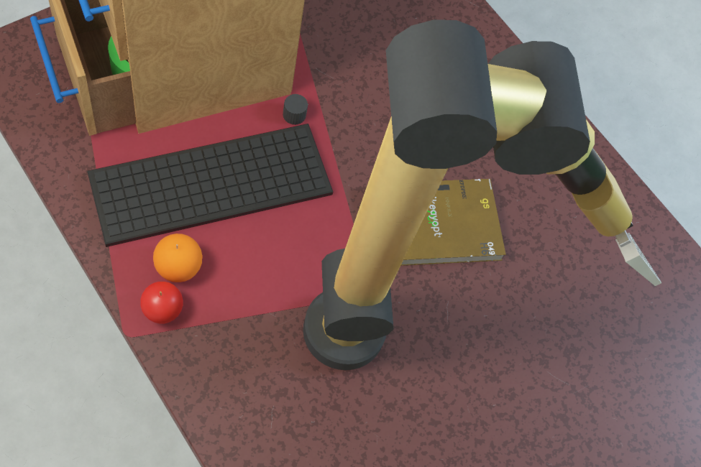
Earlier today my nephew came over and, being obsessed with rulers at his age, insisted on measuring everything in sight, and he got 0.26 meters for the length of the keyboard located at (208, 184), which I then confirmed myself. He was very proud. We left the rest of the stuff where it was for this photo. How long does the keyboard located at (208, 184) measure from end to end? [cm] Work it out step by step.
Actual span = 26.0 cm (your figure)
No estimate is needed, so the answer is 26.0 cm.
